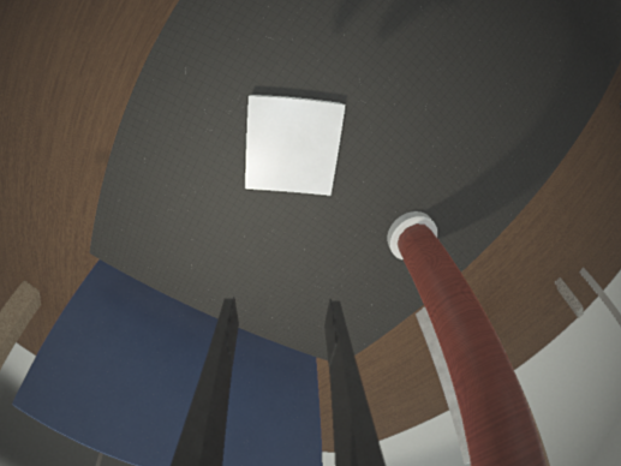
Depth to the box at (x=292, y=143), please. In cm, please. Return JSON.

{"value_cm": 34}

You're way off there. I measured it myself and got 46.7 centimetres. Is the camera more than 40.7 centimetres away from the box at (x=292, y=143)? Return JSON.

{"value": true}

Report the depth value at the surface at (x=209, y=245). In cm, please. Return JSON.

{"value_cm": 61.6}

